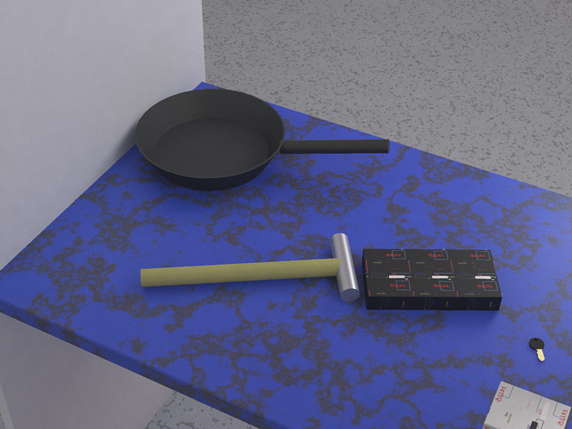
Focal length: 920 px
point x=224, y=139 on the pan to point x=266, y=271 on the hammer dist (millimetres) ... 333
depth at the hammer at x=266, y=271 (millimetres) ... 1275
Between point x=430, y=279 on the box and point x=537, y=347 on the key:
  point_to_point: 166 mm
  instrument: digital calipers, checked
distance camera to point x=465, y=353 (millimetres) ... 1201
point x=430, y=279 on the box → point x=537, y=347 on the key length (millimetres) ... 166
